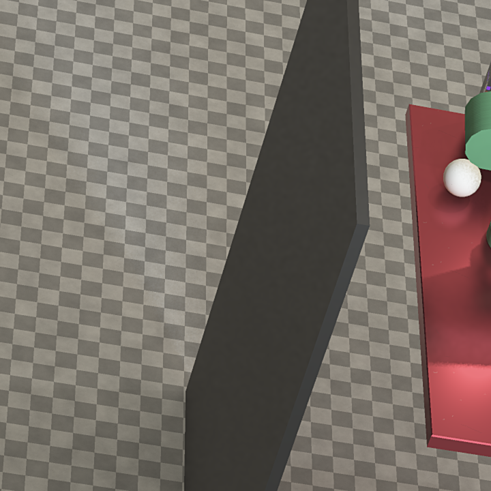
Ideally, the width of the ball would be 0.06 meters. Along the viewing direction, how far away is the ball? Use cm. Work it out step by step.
Actual size: about 6.5 cm
Endpoints: (446, 166), (476, 189)
Size in the image = sqrt((476 - 446)^2 + (189 - 166)^2) = 38 px
Focal length: about 3030 px
Distance from the camera = focal length * actual size / size in the image = 3030 * 6.5 / 38 = 518.3 cm
